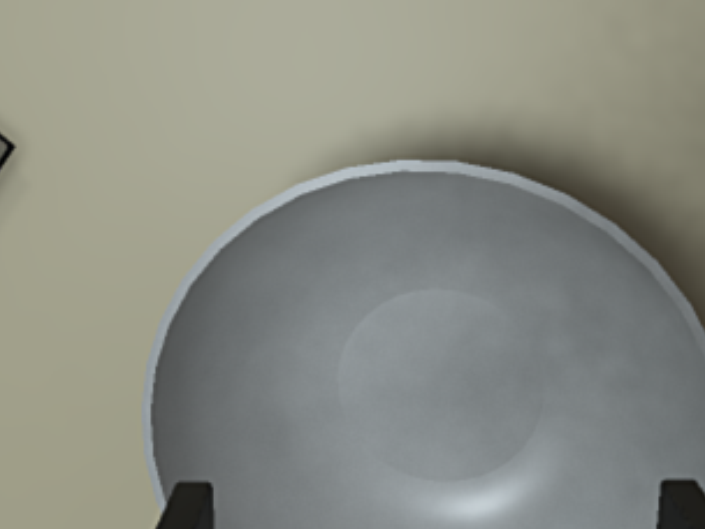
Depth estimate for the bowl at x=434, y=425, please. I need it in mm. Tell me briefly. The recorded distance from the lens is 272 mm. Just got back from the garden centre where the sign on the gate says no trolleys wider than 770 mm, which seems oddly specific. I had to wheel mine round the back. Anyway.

272 mm from the camera.

